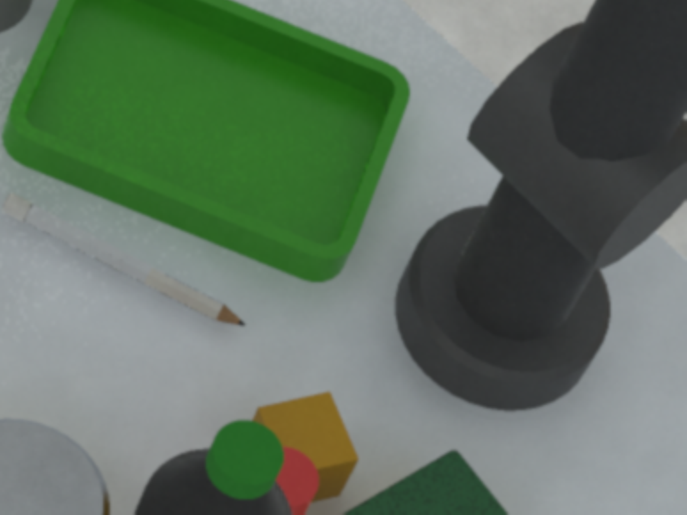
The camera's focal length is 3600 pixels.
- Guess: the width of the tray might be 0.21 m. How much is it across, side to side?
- 0.18 m
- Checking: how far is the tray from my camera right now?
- 1.8 m
